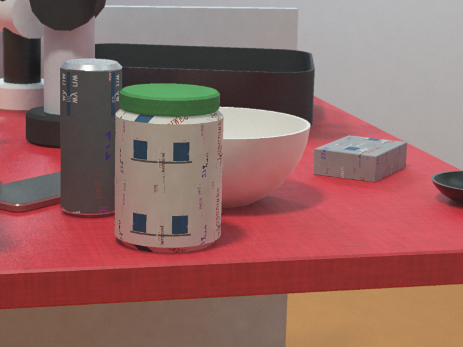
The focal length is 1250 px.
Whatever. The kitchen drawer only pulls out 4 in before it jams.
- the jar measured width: 3 in
